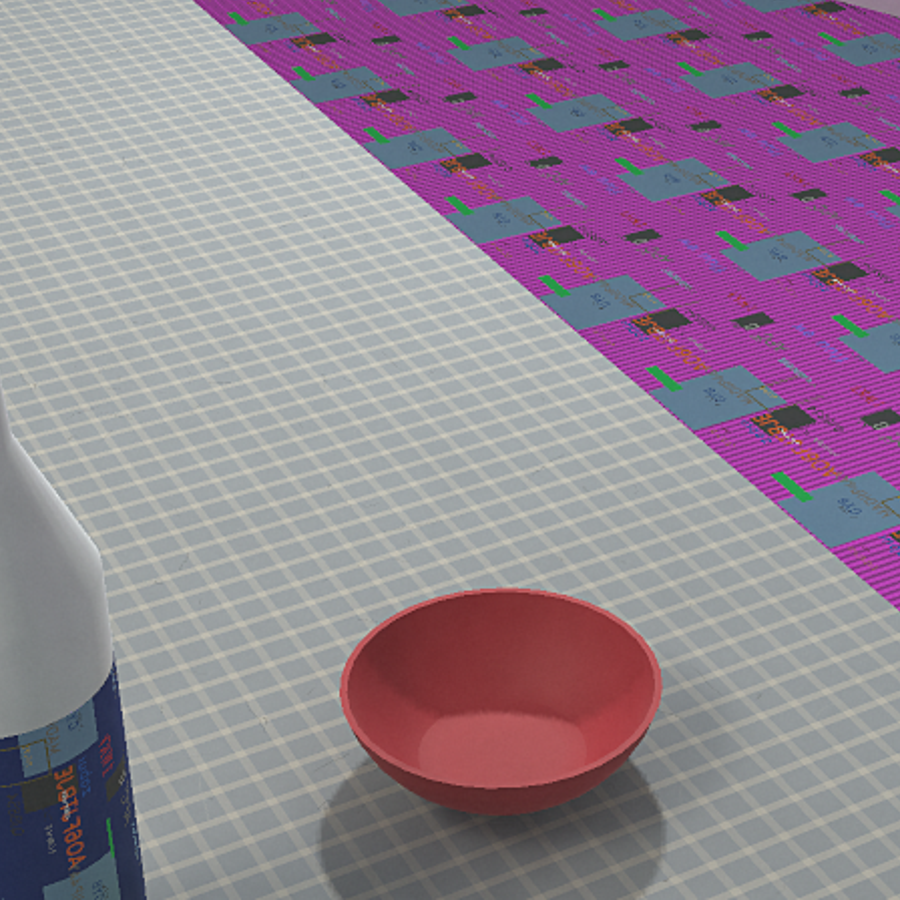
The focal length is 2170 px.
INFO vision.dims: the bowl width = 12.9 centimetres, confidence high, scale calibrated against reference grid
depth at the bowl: 93.8 centimetres.
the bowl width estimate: 12.9 centimetres.
